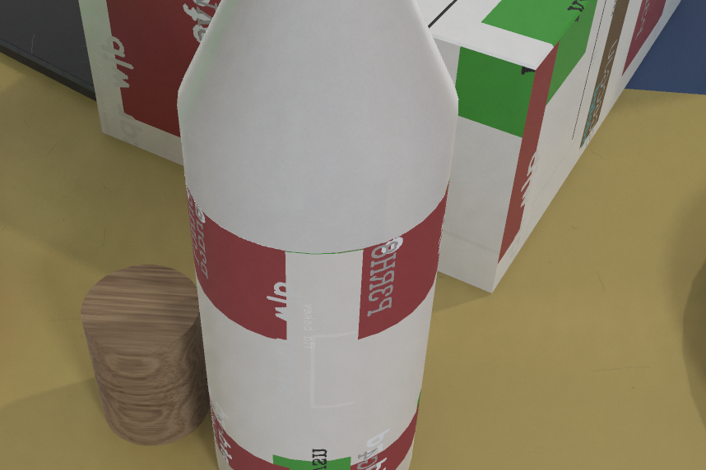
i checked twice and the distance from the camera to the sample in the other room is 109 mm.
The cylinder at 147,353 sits 273 mm from the camera.
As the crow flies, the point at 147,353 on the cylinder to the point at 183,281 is 29 mm.
